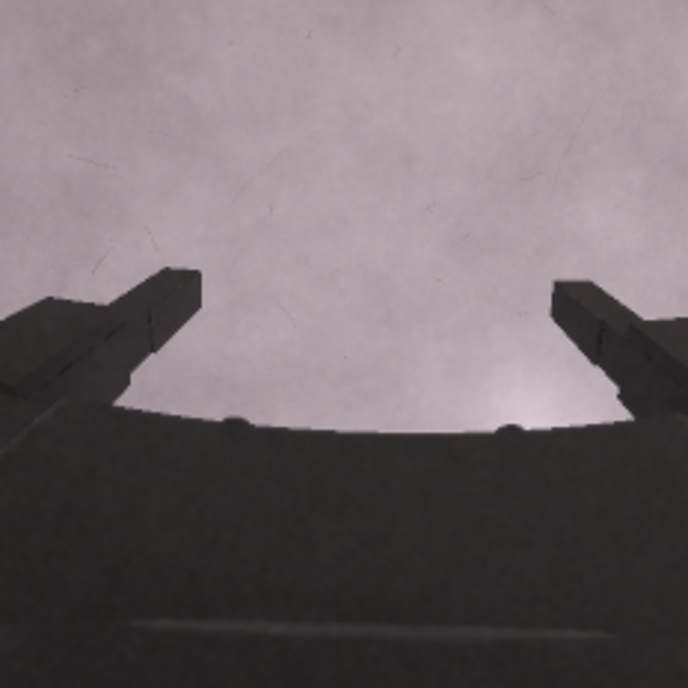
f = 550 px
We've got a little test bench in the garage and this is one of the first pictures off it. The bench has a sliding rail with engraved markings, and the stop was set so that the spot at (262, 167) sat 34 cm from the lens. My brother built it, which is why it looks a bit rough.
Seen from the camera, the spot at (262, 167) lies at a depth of 34 cm.
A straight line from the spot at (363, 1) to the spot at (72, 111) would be 22.1 cm long.
